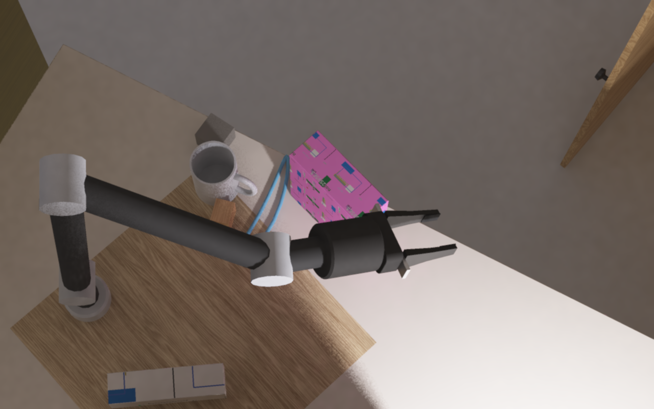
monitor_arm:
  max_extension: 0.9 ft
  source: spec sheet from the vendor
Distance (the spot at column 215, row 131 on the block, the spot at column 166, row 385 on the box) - 1.3 ft
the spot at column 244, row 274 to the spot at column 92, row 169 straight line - 1 ft
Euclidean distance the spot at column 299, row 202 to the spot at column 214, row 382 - 1.1 ft
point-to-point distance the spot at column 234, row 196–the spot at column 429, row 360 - 1.3 ft
